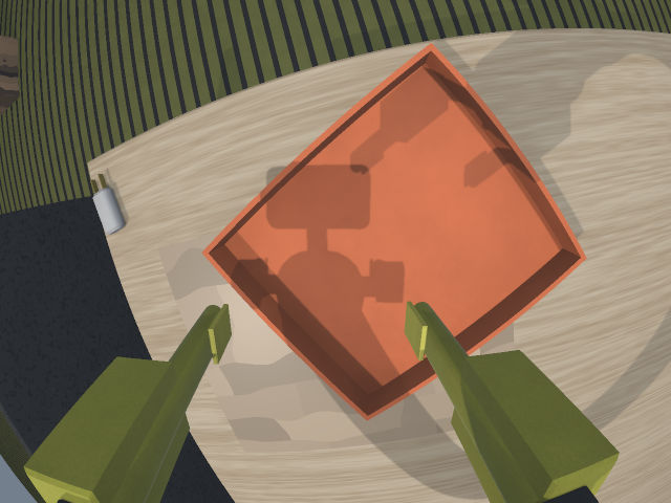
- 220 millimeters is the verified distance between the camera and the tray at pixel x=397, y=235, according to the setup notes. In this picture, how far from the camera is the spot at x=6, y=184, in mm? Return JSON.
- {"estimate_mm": 986}
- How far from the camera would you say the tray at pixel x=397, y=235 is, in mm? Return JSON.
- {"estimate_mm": 220}
